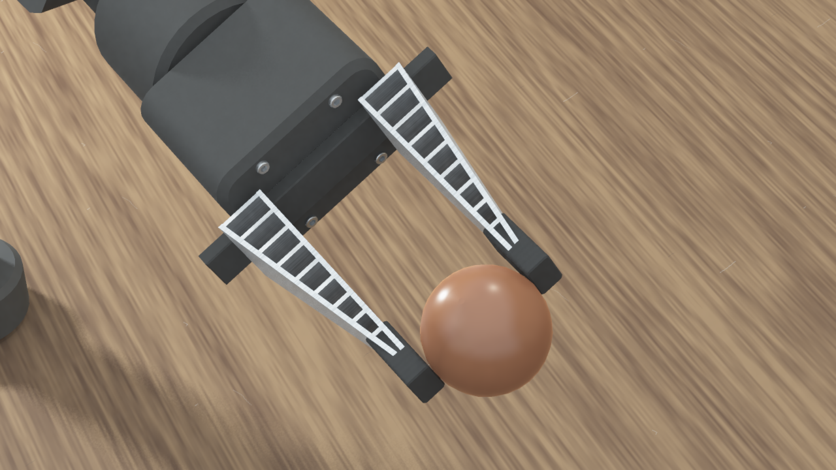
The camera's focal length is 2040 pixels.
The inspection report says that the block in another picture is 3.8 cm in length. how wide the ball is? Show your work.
Depth ≈ 65.0 cm
Edge pixels: (426, 301), (544, 360)
Apparent size = √((544 - 426)² + (360 - 301)²) = 132 px
True size = depth × apparent size / focal length = 65.0 × 132 / 2040 = 4.2 cm
